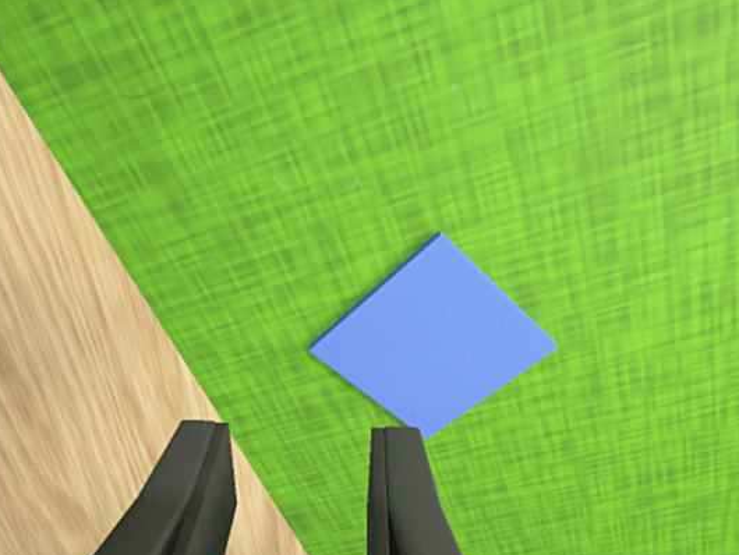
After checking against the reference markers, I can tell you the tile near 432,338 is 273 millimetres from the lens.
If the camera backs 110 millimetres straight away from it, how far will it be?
383 millimetres
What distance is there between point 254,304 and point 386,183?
87 millimetres
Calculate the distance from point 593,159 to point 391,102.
88 millimetres
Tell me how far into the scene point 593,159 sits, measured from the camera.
238 millimetres
